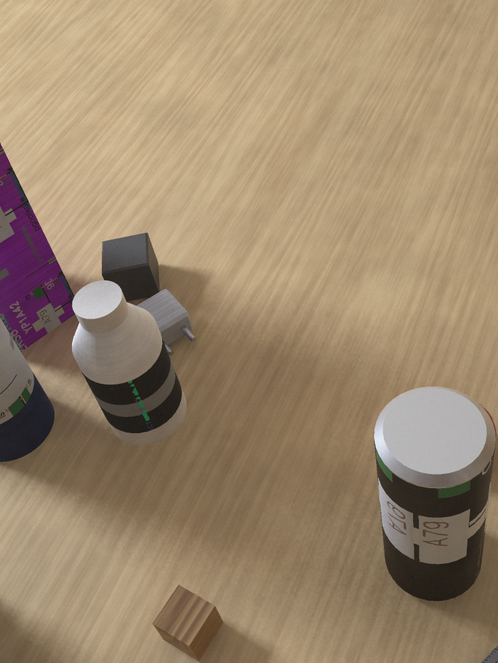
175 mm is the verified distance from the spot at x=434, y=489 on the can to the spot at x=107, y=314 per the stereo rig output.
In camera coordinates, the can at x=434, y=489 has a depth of 292 mm.
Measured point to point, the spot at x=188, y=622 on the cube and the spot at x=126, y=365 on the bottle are 123 mm apart.
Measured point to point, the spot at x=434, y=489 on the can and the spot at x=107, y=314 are 175 mm apart.
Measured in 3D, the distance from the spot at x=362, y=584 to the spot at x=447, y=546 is 70 mm.
